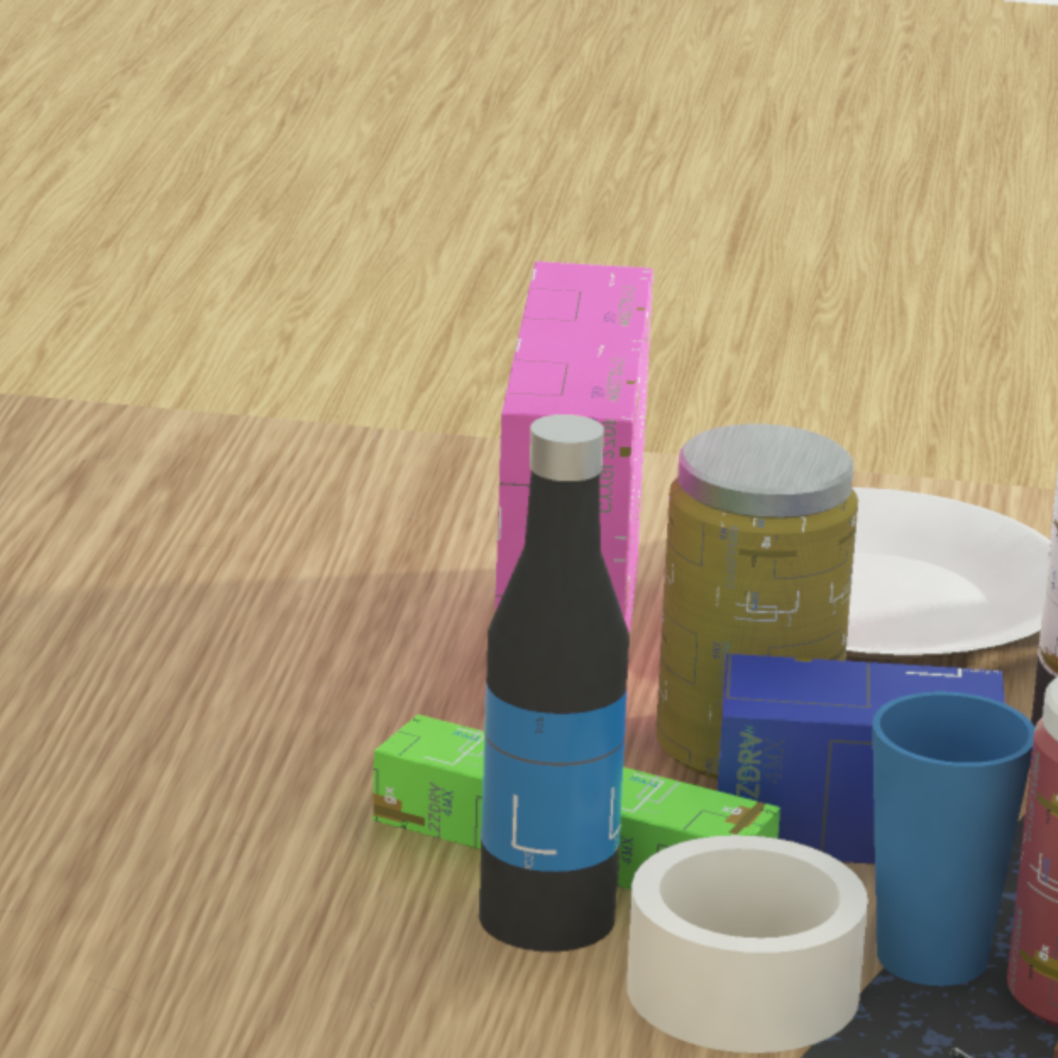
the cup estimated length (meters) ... 0.12
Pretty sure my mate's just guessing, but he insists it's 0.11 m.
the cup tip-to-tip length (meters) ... 0.12
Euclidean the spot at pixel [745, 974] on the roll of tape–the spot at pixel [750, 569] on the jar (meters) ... 0.25
